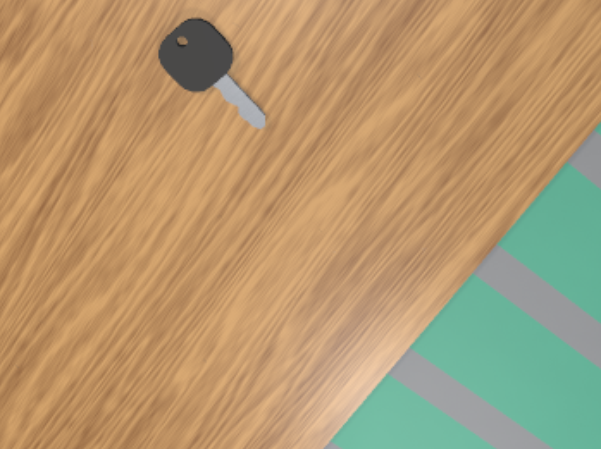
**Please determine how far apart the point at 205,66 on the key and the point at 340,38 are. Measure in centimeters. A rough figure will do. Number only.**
5

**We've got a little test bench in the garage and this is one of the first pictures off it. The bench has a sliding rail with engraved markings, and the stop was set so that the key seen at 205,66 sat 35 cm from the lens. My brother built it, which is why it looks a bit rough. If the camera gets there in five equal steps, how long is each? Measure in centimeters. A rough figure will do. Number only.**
7

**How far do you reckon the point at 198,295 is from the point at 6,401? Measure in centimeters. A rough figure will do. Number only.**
10

